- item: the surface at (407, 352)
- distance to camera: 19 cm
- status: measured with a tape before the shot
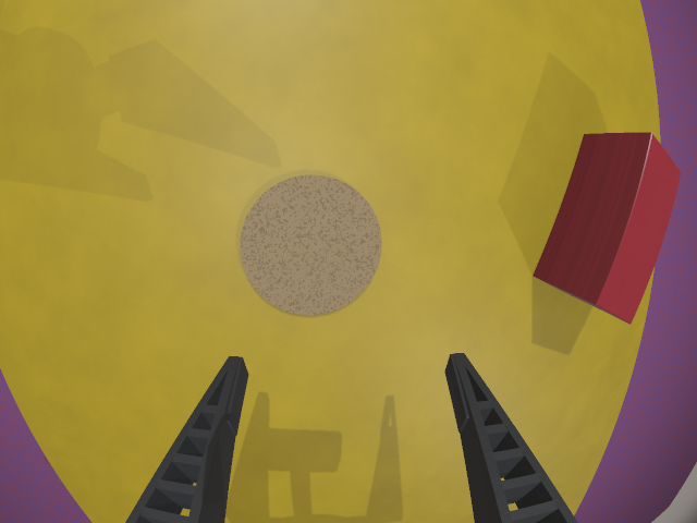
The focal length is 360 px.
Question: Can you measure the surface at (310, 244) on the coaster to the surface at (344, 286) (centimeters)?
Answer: 2.6 cm

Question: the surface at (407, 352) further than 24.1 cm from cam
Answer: no

